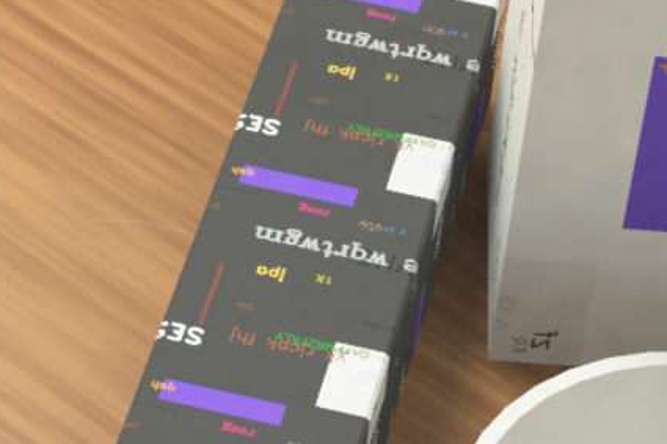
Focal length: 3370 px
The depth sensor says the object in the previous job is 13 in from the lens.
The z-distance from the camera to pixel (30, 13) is 27.5 in.
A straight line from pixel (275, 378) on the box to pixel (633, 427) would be 2.6 in long.
